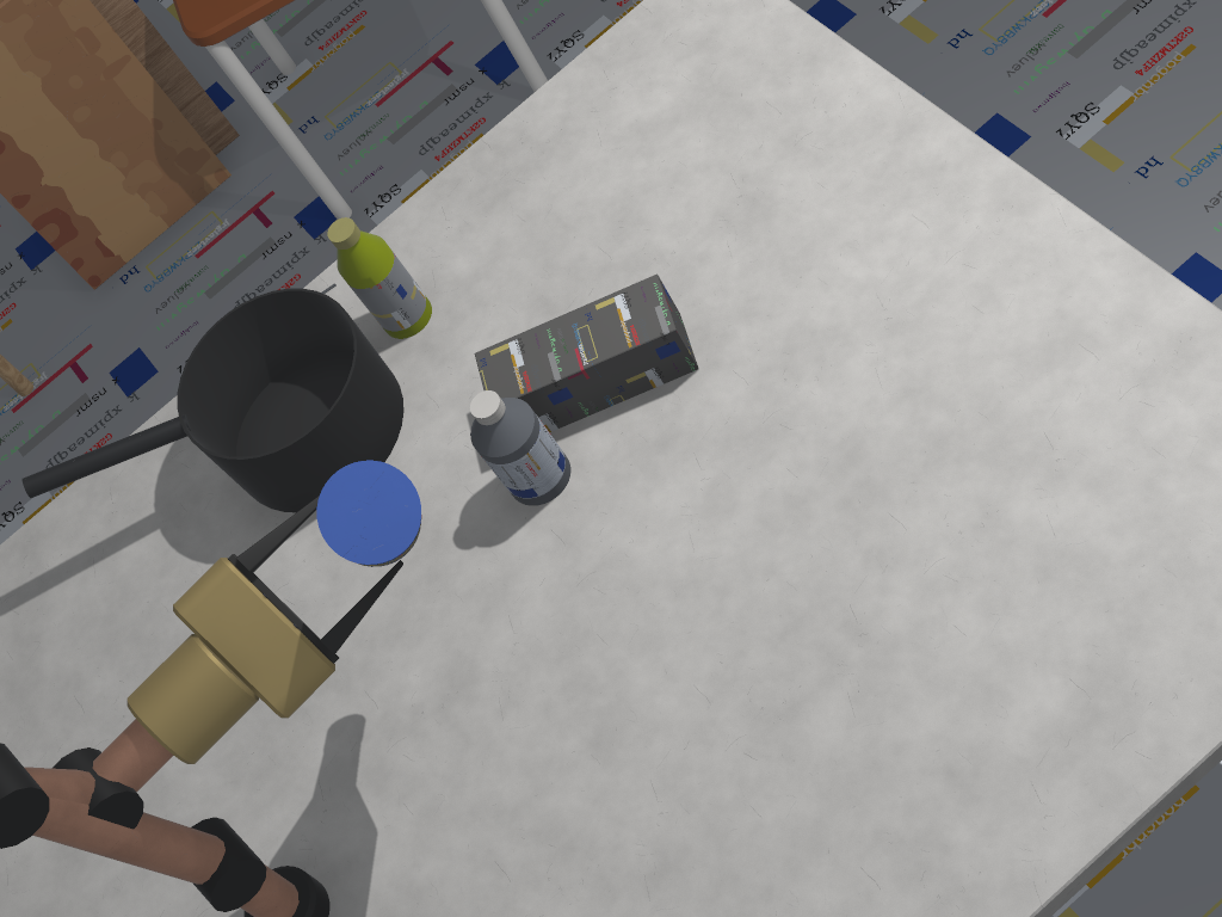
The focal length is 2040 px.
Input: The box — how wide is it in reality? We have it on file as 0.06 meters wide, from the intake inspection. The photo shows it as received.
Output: 0.06 meters.
